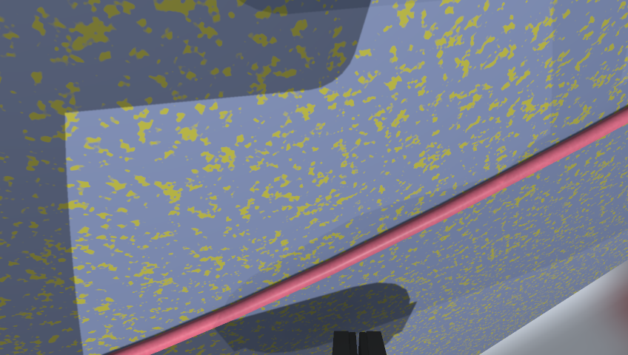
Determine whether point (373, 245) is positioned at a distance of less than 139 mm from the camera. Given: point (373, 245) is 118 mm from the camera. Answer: Yes
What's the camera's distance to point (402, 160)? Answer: 99 mm
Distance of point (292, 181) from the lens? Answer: 90 mm
